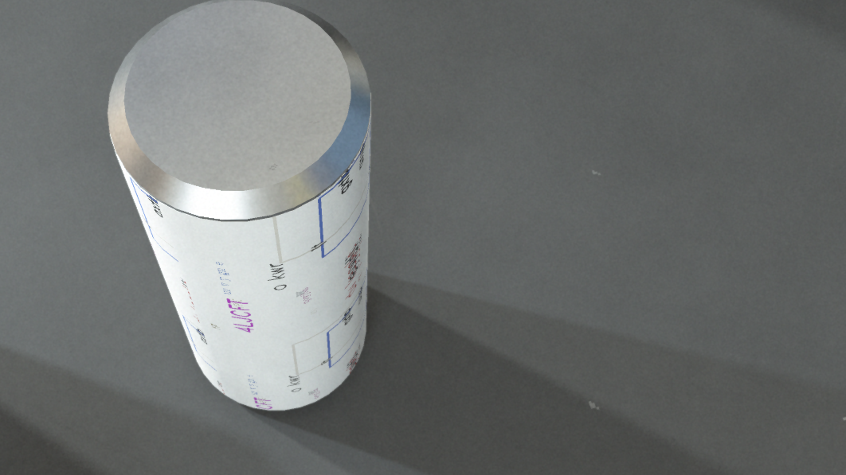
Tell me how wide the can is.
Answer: approx. 0.052 metres
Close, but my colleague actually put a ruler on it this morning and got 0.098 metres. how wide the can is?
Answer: 0.098 metres
